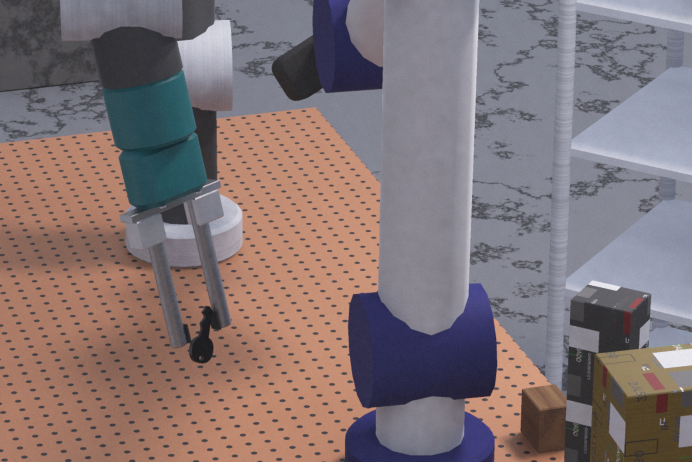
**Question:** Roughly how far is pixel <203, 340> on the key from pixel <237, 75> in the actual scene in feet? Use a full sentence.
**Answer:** The segment joining pixel <203, 340> on the key and pixel <237, 75> has a length of 9.2 ft.

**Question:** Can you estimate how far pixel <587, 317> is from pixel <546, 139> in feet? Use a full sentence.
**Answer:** The segment joining pixel <546, 139> and pixel <587, 317> has a length of 8.6 ft.

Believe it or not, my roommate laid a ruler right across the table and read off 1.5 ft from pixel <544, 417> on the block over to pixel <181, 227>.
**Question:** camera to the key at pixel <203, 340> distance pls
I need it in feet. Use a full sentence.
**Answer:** In camera coordinates, the key at pixel <203, 340> has a depth of 7.2 ft.

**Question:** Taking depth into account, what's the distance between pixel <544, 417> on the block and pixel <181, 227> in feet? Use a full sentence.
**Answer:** The Euclidean distance from pixel <544, 417> on the block to pixel <181, 227> measures 1.5 ft.

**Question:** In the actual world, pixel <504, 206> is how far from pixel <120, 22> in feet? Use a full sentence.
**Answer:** In the real scene, pixel <504, 206> and pixel <120, 22> are separated by 7.8 ft, point to point.

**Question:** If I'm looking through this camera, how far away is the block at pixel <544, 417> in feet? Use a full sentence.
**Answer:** Measured from the camera, the block at pixel <544, 417> is 7.5 ft away.

